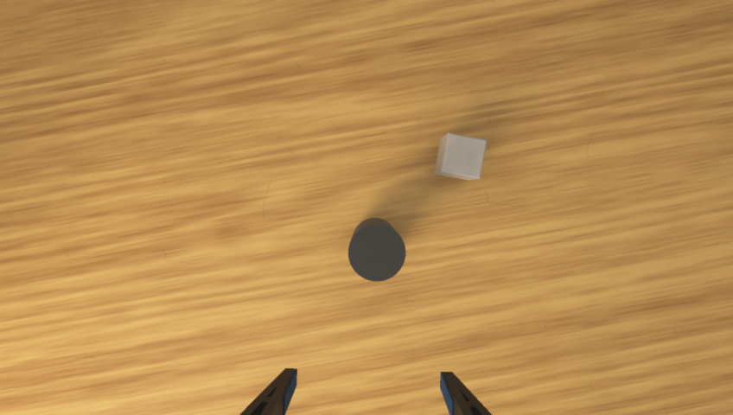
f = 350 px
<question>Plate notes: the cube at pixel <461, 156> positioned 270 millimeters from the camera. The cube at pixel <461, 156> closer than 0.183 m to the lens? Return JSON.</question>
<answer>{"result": false}</answer>
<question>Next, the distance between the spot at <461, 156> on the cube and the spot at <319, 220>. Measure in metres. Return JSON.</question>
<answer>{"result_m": 0.127}</answer>
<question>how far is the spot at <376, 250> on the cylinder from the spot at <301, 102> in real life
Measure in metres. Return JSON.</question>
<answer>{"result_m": 0.146}</answer>
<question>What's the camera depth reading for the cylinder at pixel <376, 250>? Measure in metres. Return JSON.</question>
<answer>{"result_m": 0.237}</answer>
